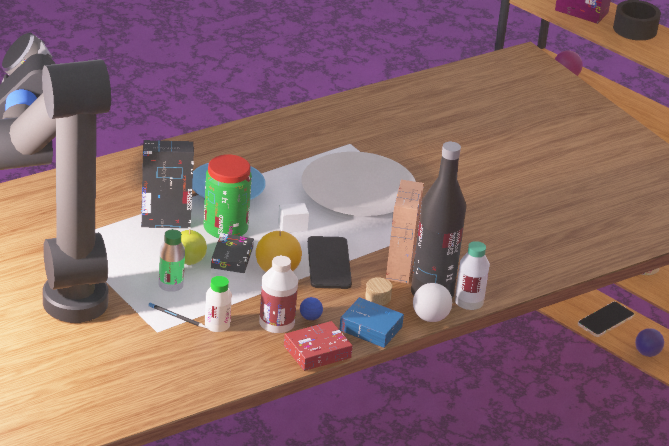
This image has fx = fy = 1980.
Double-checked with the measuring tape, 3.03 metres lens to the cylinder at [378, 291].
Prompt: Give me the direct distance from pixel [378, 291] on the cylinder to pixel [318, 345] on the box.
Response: Straight line: 0.17 metres.

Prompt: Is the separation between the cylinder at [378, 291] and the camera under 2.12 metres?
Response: no

